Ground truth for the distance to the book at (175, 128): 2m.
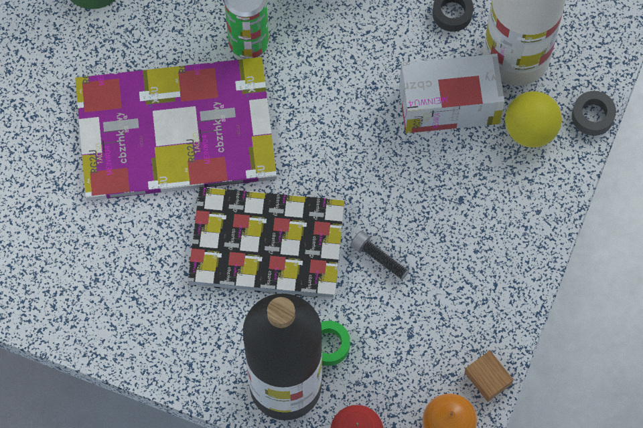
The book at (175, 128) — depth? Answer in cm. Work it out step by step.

Distance ~ 200.0 cm (given)
Answer: 200.0 cm
